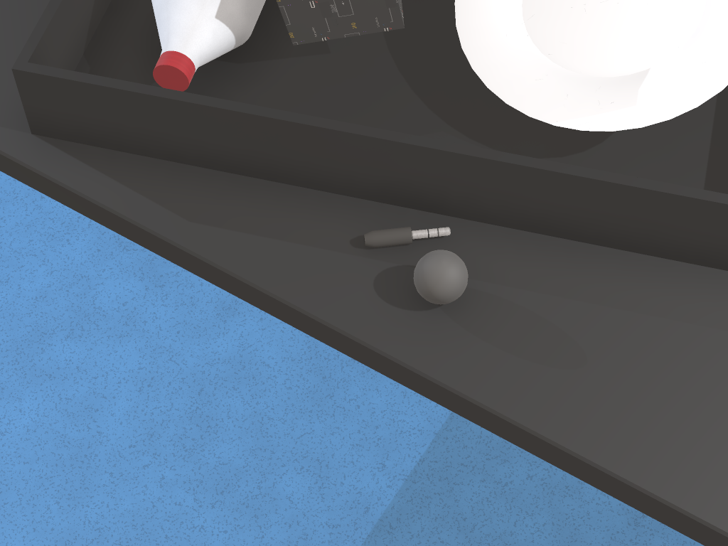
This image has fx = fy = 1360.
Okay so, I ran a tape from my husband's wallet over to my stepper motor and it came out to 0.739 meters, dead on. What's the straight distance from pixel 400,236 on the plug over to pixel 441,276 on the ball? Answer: Straight line: 0.067 meters.
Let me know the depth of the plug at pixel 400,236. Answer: Around 1.024 meters.
